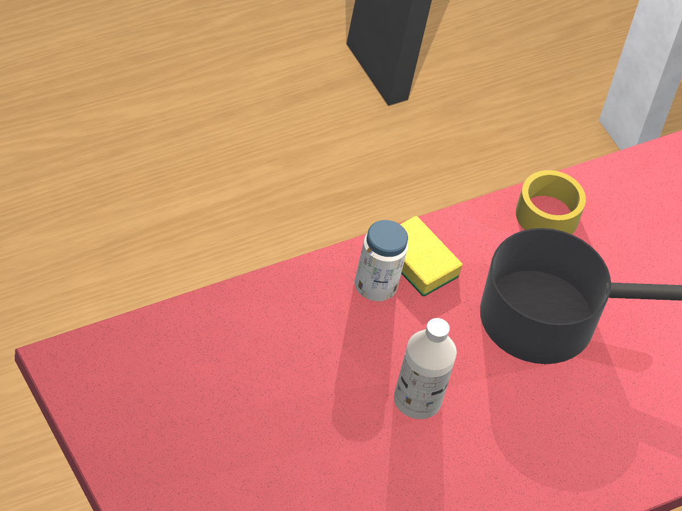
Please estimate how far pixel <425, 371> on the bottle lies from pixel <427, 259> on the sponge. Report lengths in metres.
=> 0.27 m.
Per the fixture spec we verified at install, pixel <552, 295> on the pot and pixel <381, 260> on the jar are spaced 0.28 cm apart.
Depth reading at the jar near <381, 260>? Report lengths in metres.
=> 3.25 m.
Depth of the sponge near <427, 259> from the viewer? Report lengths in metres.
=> 3.35 m.
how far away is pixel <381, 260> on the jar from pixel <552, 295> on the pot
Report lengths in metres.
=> That 0.28 cm doesn't fit this picture. I'd estimate 0.28 m.
